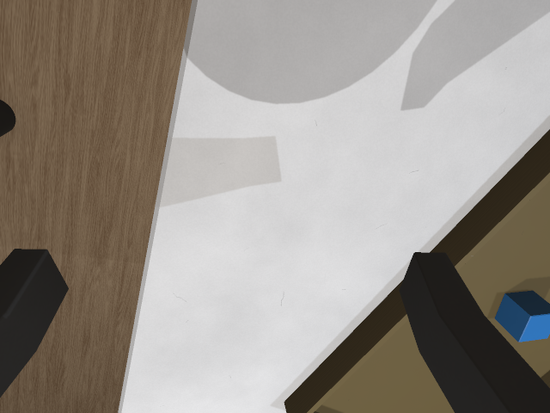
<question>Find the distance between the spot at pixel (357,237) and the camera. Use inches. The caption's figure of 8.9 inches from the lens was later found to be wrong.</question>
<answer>I'd estimate 7.5 inches.</answer>
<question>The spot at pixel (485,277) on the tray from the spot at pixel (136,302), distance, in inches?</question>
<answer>That's roughly 46.5 inches.</answer>
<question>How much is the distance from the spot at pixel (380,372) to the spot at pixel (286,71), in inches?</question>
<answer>Somewhere around 7.8 inches.</answer>
